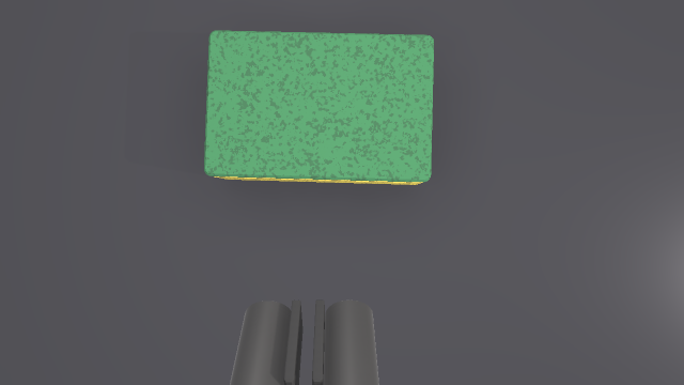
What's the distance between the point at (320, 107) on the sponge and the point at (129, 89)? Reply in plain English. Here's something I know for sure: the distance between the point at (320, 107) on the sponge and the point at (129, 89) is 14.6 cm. The segment joining the point at (320, 107) on the sponge and the point at (129, 89) has a length of 14.6 cm.
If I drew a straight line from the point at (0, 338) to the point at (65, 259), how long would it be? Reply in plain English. The direct distance between the point at (0, 338) and the point at (65, 259) works out to 7.2 cm.
